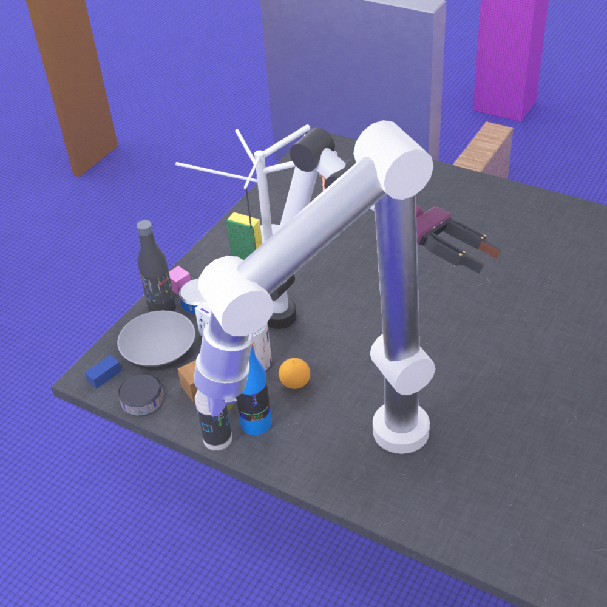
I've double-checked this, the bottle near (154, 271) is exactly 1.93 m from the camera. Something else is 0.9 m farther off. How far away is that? 2.83 m
